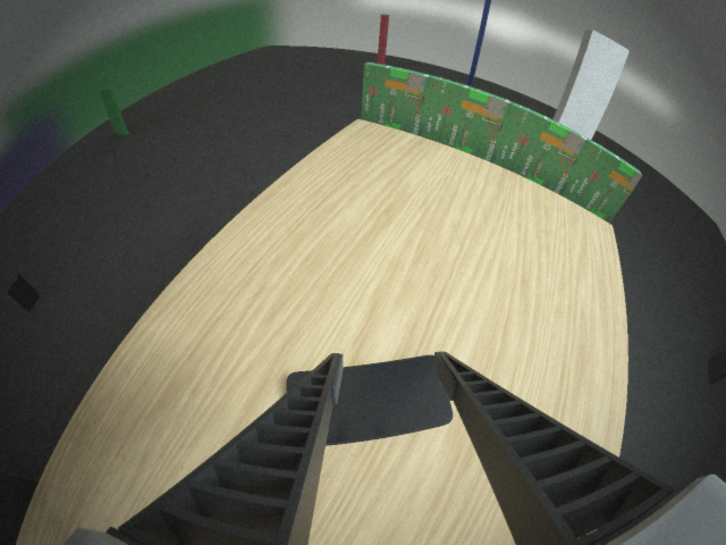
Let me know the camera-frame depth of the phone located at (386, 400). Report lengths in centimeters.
About 23.4 centimeters
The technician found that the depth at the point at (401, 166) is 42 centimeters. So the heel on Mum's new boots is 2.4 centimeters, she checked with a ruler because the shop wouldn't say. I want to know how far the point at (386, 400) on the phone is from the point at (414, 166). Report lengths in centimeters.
About 34.2 centimeters
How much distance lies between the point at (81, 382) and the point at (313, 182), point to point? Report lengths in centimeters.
About 124.8 centimeters
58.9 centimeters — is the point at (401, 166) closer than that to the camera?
Yes
